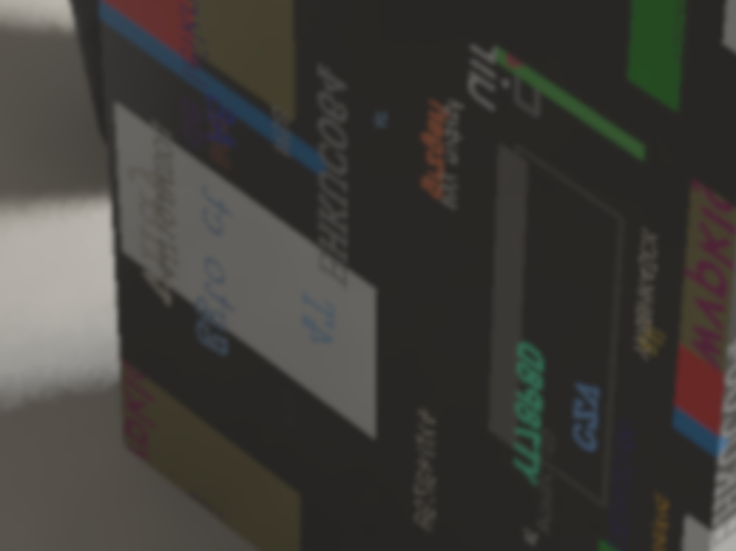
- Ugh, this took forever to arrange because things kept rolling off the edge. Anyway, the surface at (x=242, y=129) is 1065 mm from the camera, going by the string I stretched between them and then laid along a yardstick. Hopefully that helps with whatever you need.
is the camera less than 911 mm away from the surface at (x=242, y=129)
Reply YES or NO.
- NO
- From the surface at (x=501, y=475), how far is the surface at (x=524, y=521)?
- 13 mm
